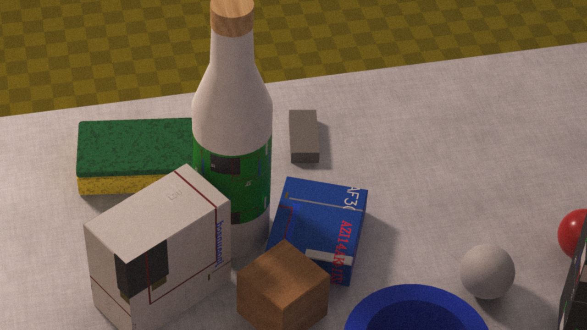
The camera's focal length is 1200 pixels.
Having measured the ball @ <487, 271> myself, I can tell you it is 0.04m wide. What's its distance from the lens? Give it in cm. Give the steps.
Real size = 4.0 cm (your figure)
Opposite edges: (459, 271), (515, 271)
Apparent size = 515 - 459 = 56 px
Depth = focal length * real size / apparent size = 1200 * 4.0 / 56 = 85.7 cm
